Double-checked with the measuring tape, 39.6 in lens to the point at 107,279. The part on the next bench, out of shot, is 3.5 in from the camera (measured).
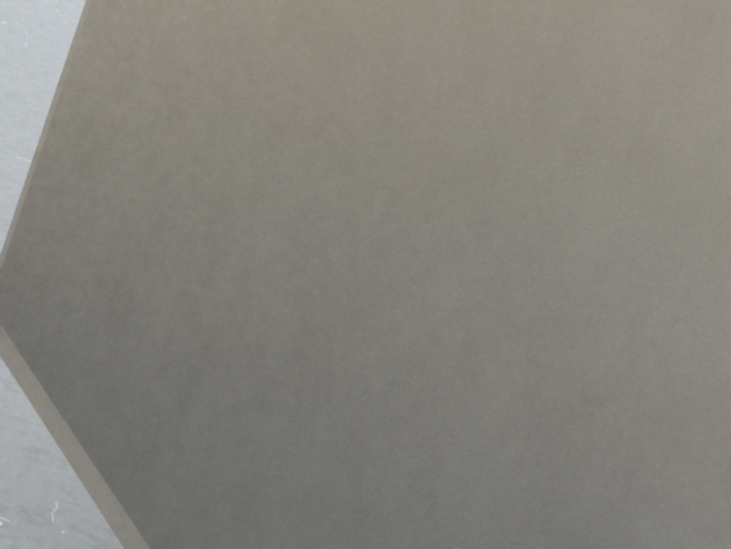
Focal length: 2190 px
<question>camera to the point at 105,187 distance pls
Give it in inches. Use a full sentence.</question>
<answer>The point at 105,187 has a depth from the camera of 40.7 in.</answer>
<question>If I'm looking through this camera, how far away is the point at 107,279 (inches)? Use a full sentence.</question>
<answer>The point at 107,279 has a depth from the camera of 39.6 in.</answer>
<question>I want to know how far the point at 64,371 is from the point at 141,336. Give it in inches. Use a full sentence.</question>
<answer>In the real scene, the point at 64,371 and the point at 141,336 are separated by 3.3 in, point to point.</answer>
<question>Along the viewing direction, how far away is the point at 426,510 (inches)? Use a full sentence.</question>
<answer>In camera coordinates, the point at 426,510 has a depth of 28.2 in.</answer>
